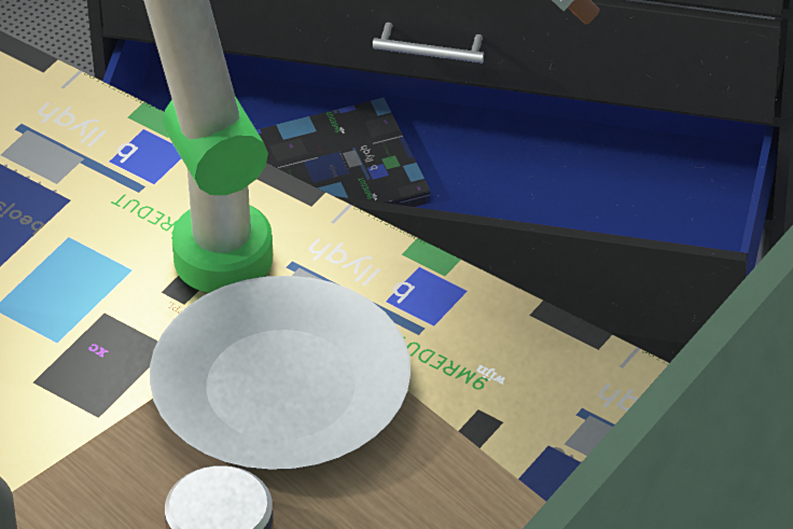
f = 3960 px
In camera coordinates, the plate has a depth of 3.3 m.
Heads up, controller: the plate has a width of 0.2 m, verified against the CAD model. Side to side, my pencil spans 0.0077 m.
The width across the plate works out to 0.2 m.
